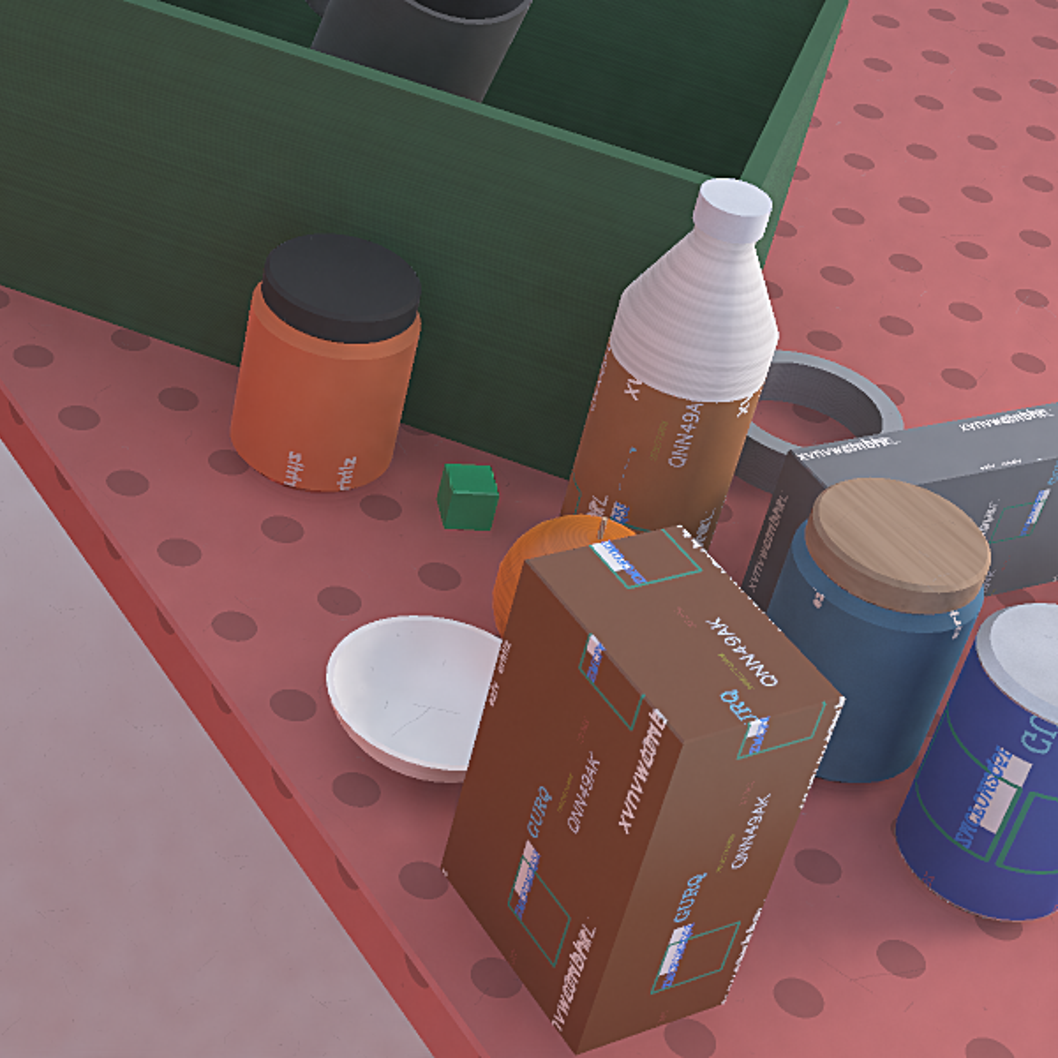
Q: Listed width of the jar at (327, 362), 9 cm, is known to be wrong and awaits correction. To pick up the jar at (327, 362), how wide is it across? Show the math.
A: Depth ~ 105.8 cm
Endpoints: (244, 347), (408, 380)
Apparent span = sqrt((408 - 244)**2 + (380 - 347)**2) = 167 px
Focal length ~ 2360 px
Actual span = depth * apparent span / focal length = 105.8 * 167 / 2360 = 7.5 cm
